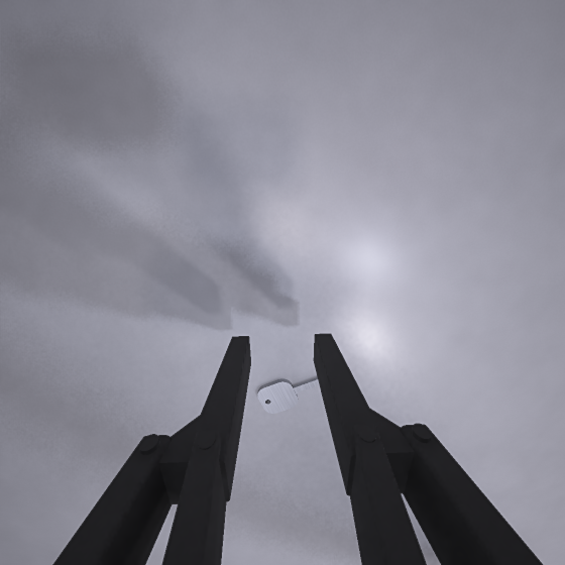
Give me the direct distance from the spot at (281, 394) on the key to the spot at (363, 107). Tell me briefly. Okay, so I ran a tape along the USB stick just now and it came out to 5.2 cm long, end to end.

Around 17.2 cm.

